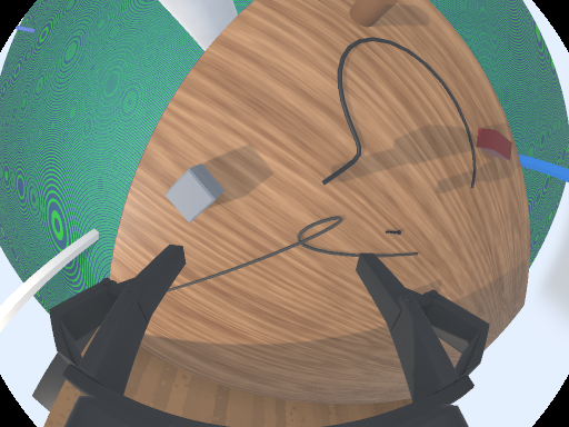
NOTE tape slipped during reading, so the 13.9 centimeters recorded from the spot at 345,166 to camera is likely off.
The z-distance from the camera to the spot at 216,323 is 22.6 centimeters.
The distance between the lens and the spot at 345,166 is 16.1 centimeters.
